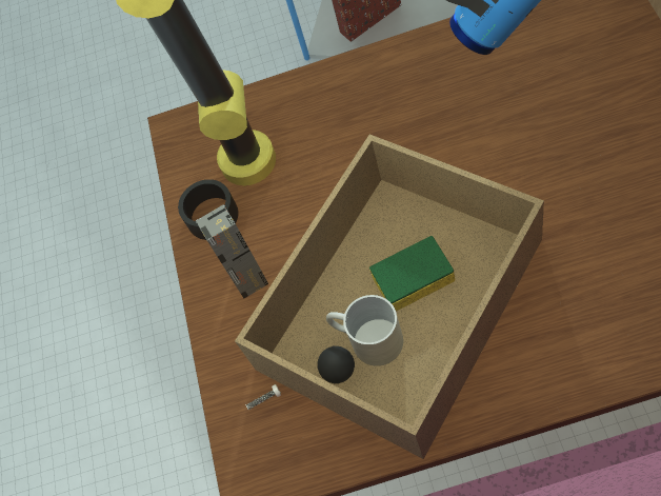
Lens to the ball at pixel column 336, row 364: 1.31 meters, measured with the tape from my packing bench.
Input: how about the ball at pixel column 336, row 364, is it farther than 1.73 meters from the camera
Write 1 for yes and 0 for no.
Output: 0
